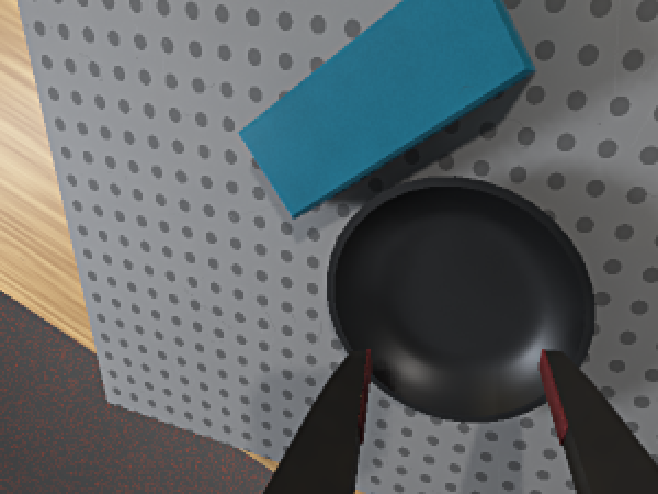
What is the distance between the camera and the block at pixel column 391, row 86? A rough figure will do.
0.13 m
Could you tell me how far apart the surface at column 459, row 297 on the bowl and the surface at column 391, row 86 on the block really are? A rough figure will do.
0.08 m
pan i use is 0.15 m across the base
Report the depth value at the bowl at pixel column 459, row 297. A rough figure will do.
0.16 m
